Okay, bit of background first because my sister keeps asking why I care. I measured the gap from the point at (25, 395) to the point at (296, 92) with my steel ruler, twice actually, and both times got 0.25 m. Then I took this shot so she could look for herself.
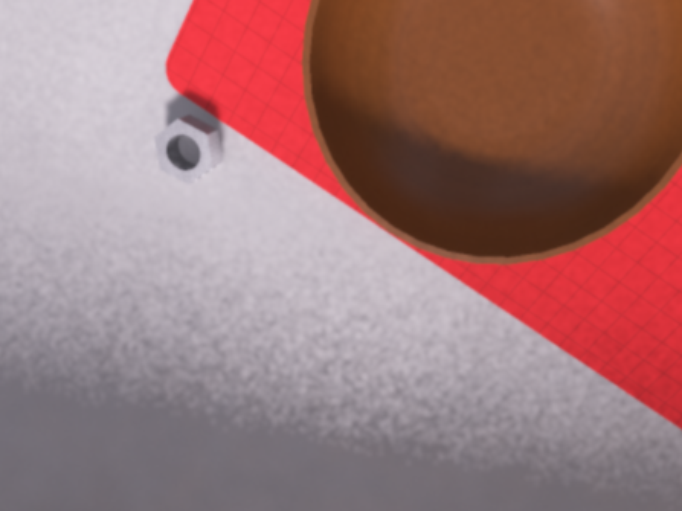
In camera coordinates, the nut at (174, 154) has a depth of 0.314 m.
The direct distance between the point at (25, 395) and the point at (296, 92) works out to 0.25 m.
